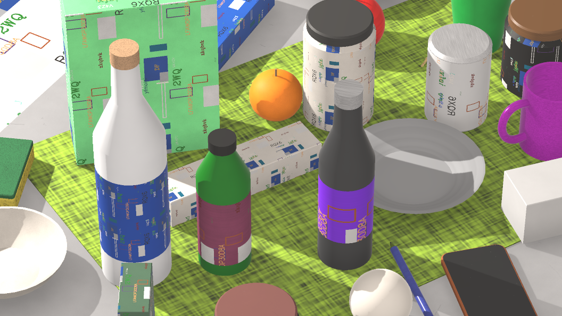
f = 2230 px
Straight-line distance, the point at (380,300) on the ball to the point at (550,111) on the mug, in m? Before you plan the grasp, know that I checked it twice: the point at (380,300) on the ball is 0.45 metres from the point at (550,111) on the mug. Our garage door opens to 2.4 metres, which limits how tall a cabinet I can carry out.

0.45 metres

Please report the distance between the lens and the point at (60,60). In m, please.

about 5.06 metres

